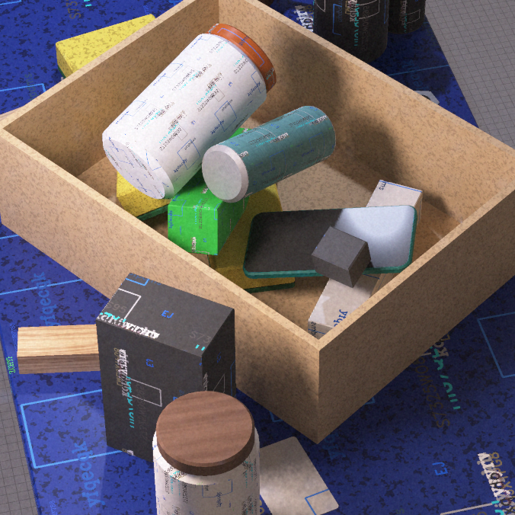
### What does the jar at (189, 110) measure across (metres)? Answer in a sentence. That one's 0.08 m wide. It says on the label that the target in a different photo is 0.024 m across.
The stated value is 0.08 m.

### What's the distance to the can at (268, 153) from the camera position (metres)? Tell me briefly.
1.86 m from the camera.

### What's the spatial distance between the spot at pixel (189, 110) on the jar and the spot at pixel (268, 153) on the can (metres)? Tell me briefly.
Straight line: 0.08 m.

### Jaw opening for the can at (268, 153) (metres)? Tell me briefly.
0.05 m

